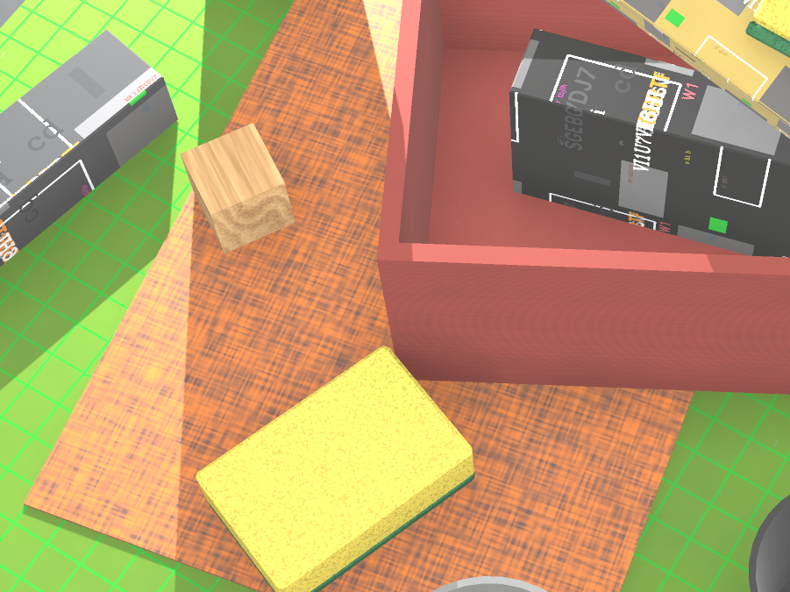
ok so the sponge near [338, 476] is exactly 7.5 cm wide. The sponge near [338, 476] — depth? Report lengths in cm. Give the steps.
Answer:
Physical size ~ 7.5 cm (as stated)
Edges: (291, 408), (387, 541)
Size in the image = sqrt((387 - 291)**2 + (541 - 408)**2) = 164 px
Focal length ~ 1750 px
Distance from the camera = focal length * physical size / size in the image = 1750 * 7.5 / 164 = 80.0 cm
